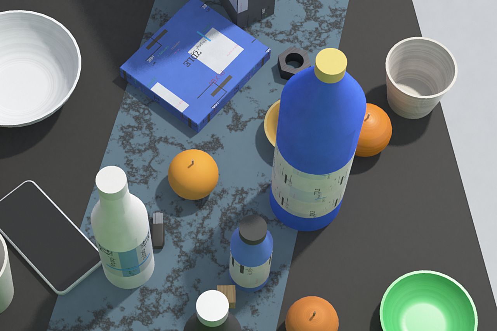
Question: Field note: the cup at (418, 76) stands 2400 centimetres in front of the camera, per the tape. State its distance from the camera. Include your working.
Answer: 2400 centimetres can't be right, so I'll go by the picture.
Real span ~ 8.7 cm
Edge pixels: (388, 52), (442, 97)
Apparent span = sqrt((442 - 388)**2 + (97 - 52)**2) = 70 px
Focal length ~ 1010 px
Distance = focal length * real span / apparent span = 1010 * 8.7 / 70 = 125.5 cm
